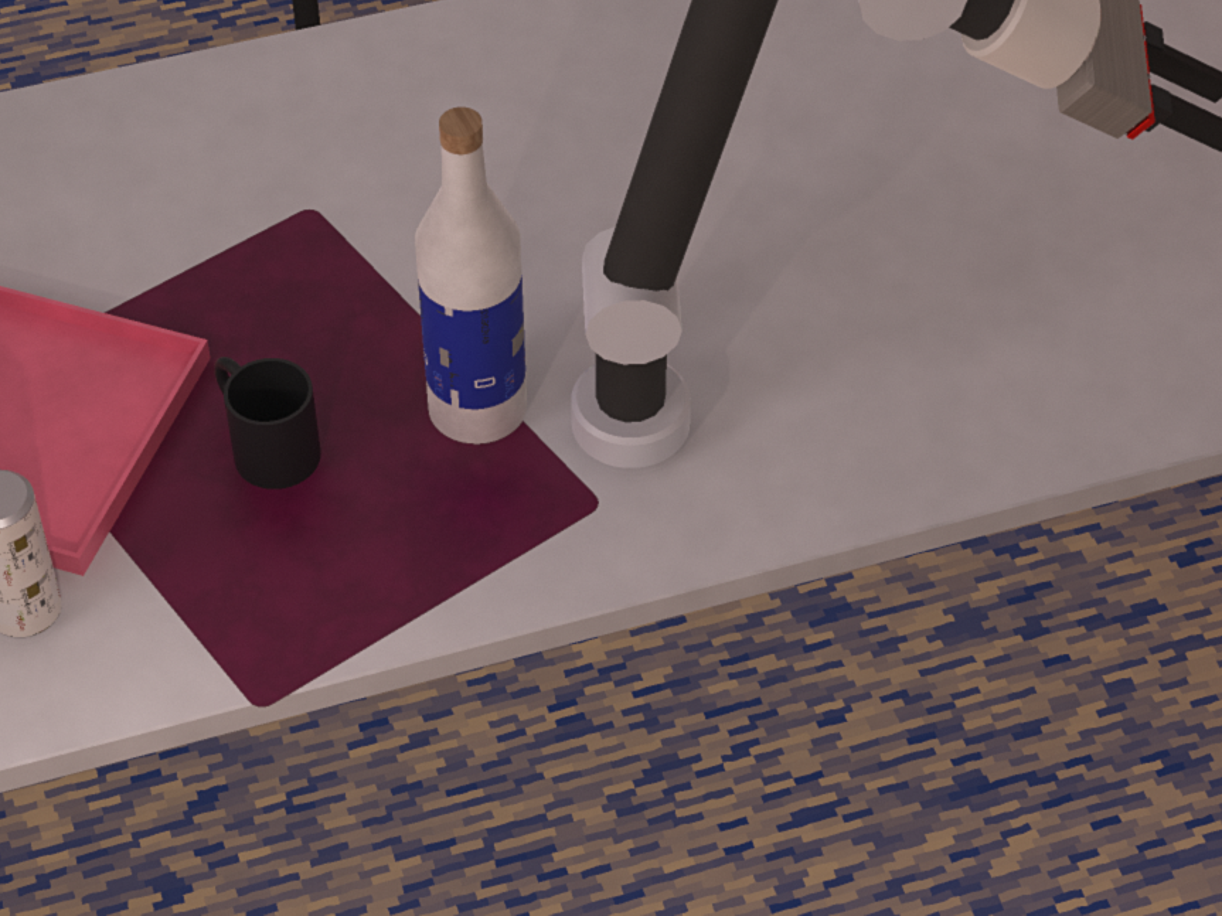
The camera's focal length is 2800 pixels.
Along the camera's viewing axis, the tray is 2.15 m out.
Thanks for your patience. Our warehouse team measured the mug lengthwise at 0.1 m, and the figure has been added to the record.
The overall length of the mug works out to 0.1 m.
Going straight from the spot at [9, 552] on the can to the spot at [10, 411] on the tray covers 0.25 m.
